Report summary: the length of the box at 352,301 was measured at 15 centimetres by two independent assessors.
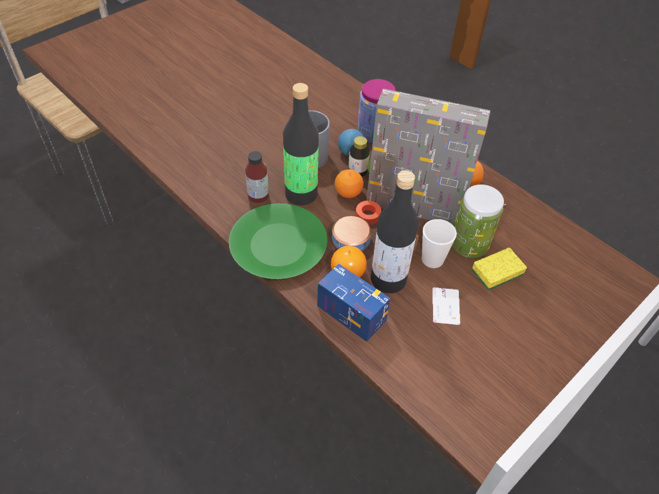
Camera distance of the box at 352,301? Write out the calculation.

Physical size ≈ 15.0 cm (as stated)
Opposite edges: (322, 279), (383, 323)
Apparent size = √((383 - 322)² + (323 - 279)²) = 75 px
Focal length ≈ 620 px
Distance = focal length × physical size / apparent size = 620 × 15.0 / 75 = 124.0 cm
